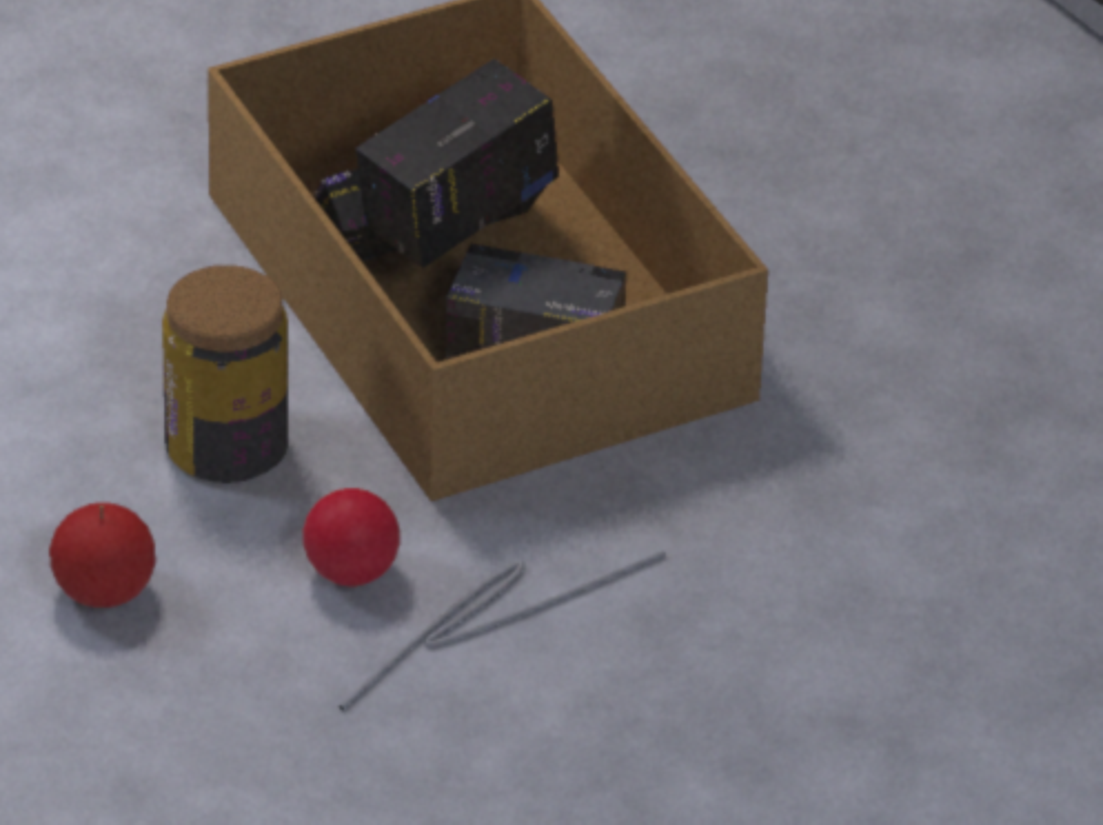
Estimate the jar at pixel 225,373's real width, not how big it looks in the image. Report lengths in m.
~0.08m

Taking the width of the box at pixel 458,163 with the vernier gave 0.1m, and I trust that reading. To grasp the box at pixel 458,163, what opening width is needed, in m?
0.1m

